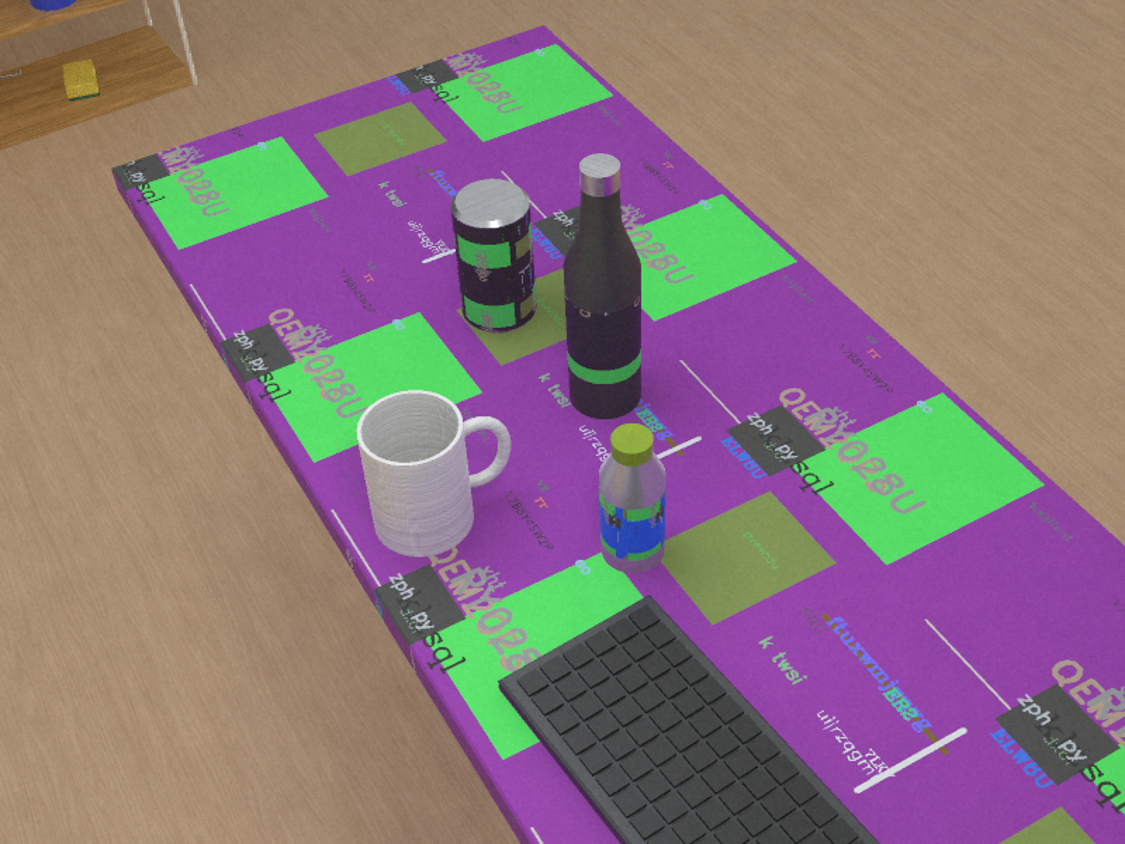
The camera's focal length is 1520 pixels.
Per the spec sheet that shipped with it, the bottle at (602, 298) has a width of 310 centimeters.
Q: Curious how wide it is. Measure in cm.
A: 310 centimeters can't be right. It looks like about 5.8 centimeters.
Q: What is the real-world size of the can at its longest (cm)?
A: 13.3 centimeters
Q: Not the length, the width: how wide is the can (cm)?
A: 6.3 centimeters
